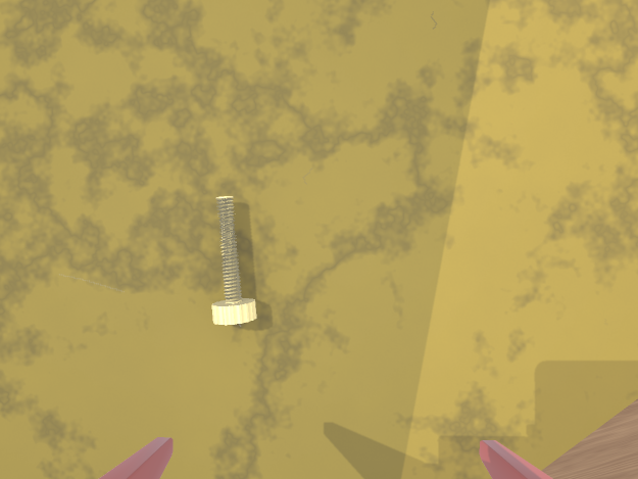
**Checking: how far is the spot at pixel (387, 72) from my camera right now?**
Approx. 7.8 inches.

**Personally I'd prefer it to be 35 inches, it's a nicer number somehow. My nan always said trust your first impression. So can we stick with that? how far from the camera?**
Approx. 7.8 inches.

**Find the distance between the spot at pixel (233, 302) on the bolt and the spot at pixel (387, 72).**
Approx. 4.9 inches.

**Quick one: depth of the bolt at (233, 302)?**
Approx. 7.5 inches.

